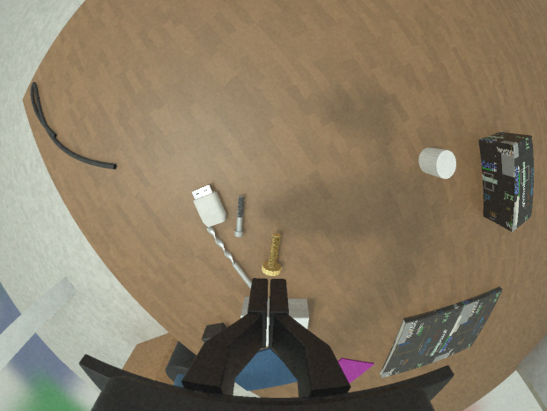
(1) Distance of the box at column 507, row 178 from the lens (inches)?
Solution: It's 6 inches away.
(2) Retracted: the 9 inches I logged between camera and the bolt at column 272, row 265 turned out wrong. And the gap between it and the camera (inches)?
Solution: Roughly 8 inches.
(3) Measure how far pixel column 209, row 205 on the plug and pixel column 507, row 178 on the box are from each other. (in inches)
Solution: Straight line: 12 inches.
